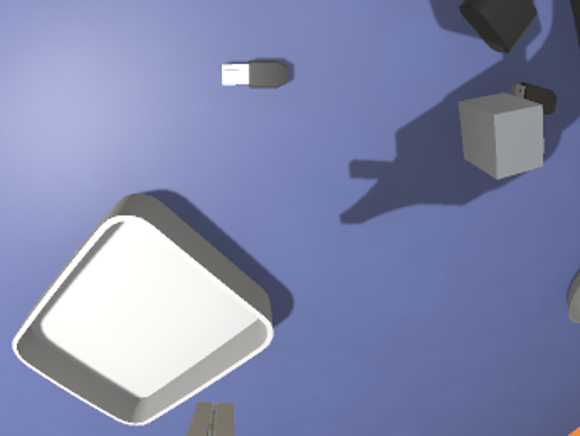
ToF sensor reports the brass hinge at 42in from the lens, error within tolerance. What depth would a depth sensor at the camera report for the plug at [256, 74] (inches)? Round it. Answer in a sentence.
It's roughly 8in from the lens.

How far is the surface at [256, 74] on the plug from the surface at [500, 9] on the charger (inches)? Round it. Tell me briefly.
About 6in, straight-line.

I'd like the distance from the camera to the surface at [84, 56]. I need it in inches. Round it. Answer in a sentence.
I'd estimate 7in.

